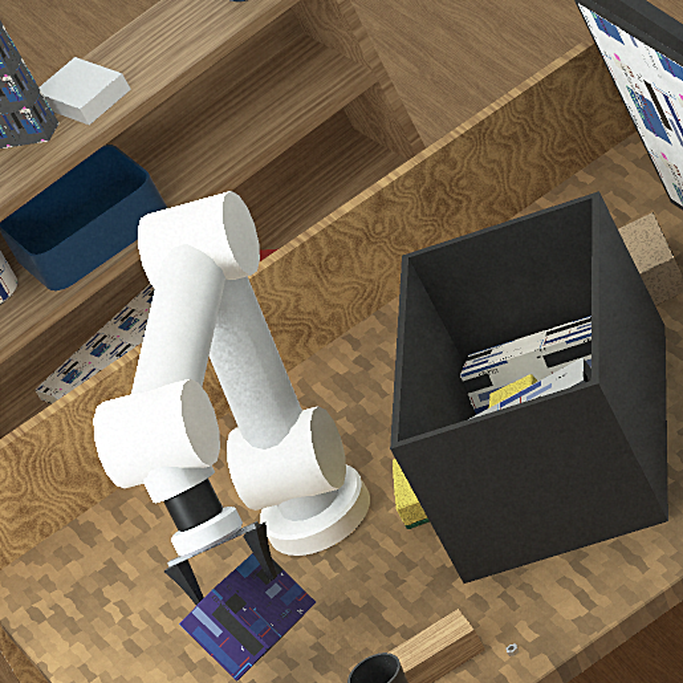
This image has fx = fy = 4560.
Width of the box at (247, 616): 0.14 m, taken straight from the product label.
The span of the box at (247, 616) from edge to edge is 0.14 m.
